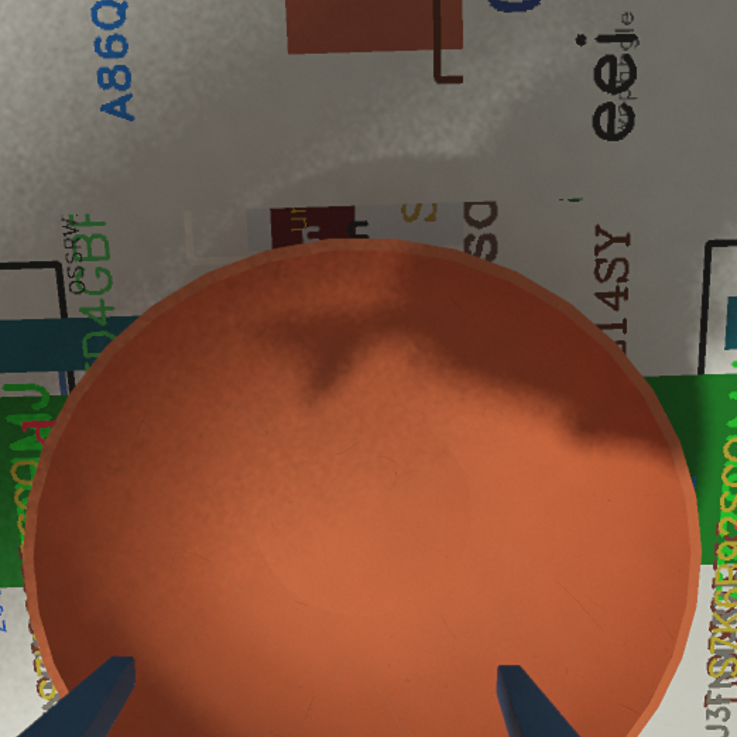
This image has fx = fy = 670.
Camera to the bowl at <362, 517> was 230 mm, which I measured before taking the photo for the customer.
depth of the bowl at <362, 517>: 230 mm
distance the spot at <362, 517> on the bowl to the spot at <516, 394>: 68 mm
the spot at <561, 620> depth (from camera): 220 mm
